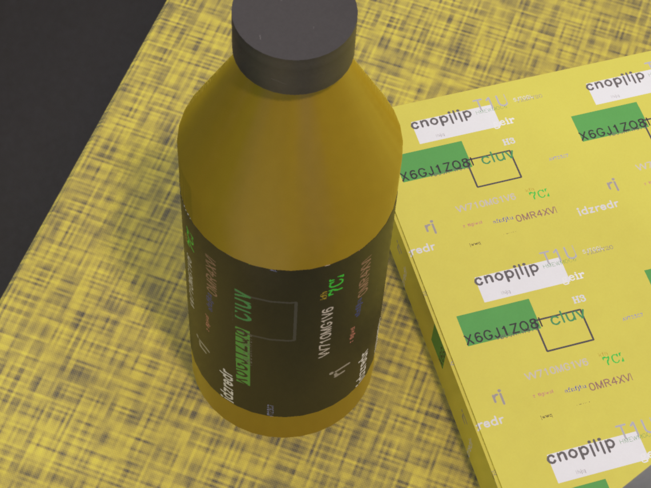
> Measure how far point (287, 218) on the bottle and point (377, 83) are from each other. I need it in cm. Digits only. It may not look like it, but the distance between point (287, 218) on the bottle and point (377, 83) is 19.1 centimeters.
19.1
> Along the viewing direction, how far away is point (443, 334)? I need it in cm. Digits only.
49.6
